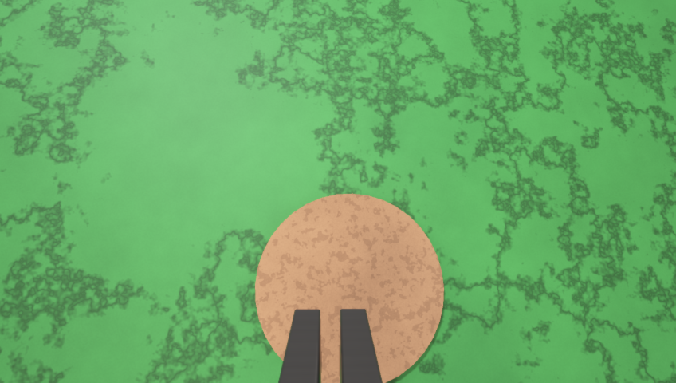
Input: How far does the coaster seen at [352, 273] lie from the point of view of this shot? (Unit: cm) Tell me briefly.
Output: Around 18.9 cm.
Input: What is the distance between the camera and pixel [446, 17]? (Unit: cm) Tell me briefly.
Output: Estimated at 23.2 cm.
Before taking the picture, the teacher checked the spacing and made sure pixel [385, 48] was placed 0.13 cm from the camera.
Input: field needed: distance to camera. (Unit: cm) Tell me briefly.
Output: 0.13 cm can't be right. It looks like about 22.4 cm.
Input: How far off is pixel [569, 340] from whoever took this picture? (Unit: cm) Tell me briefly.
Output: Looks like 19.4 cm.
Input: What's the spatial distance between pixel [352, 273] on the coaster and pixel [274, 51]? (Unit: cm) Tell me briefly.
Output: Close to 13.5 cm.
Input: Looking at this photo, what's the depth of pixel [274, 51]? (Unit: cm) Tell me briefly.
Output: About 21.8 cm from the camera.
